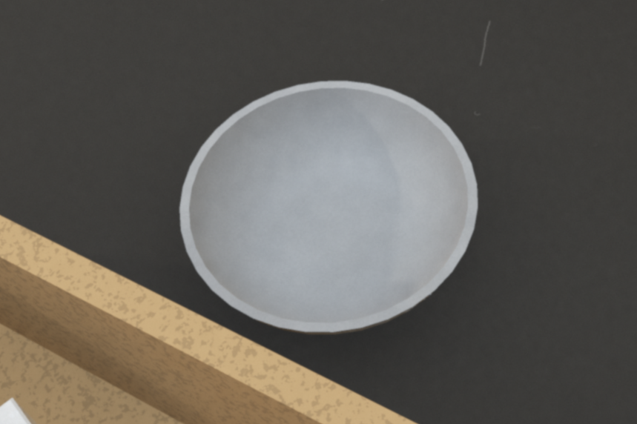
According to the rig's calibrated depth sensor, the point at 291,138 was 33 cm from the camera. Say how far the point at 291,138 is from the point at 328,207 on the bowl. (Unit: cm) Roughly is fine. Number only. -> 3
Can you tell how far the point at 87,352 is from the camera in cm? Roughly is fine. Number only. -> 28
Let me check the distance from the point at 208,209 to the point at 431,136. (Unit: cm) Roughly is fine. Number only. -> 7
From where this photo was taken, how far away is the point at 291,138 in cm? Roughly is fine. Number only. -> 33
